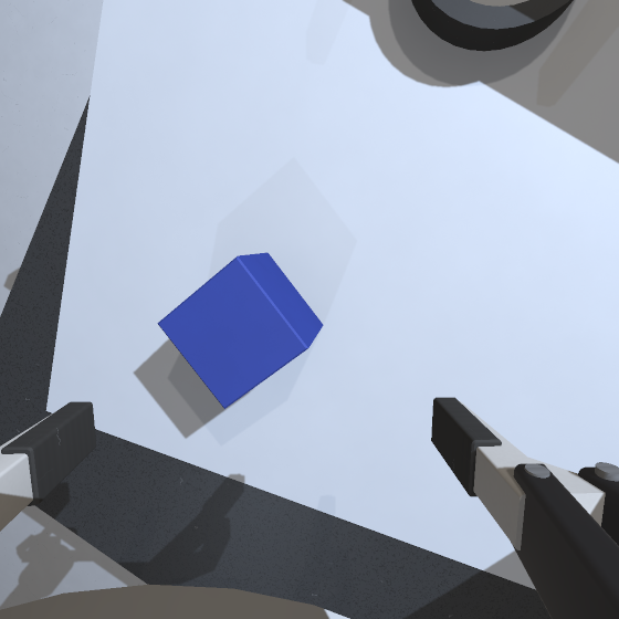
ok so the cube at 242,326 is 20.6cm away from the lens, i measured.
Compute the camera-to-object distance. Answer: 20.6cm from the camera.
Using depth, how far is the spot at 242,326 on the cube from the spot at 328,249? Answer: It comes to 8cm.
